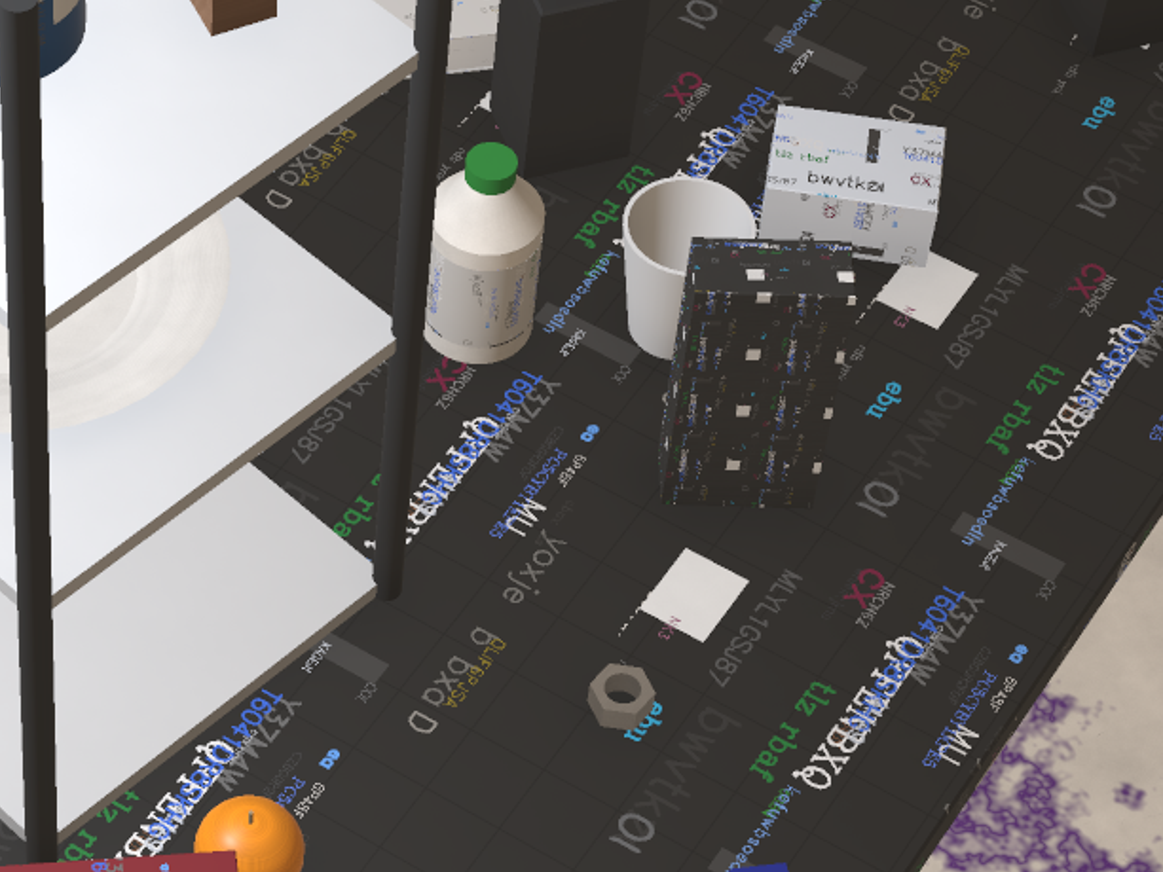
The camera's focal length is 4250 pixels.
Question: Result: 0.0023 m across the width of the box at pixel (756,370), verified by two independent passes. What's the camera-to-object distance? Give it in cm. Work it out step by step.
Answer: 0.0023 m can't be right, so I'll go by the picture.
Real span ~ 9.6 cm
Edge pixels: (672, 359), (837, 385)
Span in the image = sqrt((837 - 672)**2 + (385 - 359)**2) = 167 px
Distance from the camera = focal length * real span / span in the image = 4250 * 9.6 / 167 = 244.3 cm
